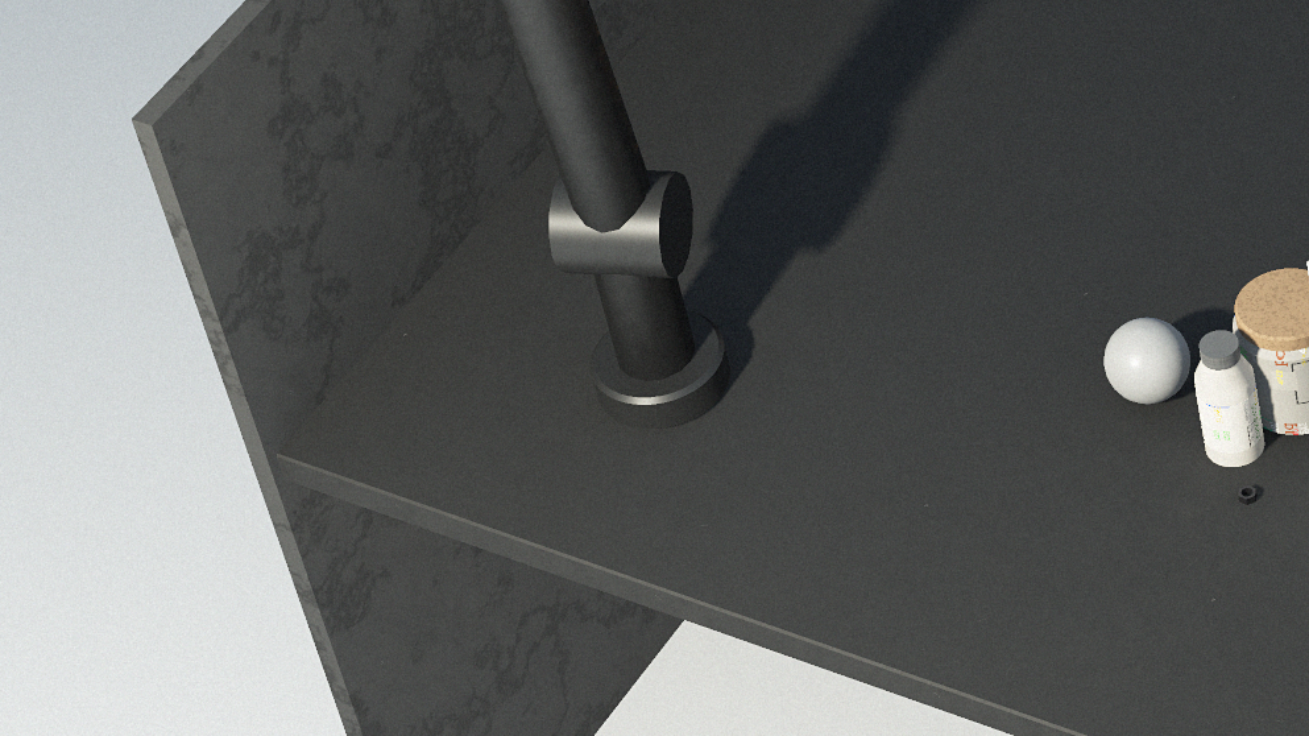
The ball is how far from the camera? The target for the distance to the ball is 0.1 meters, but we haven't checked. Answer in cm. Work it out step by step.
True size ≈ 6.5 cm
Edges: (1105, 360), (1189, 360)
Size in the image = 1189 − 1105 = 84 px
Focal length ≈ 4860 px
Distance from the camera = focal length × true size ÷ size in the image = 4860 × 6.5 ÷ 84 = 376.1 cm
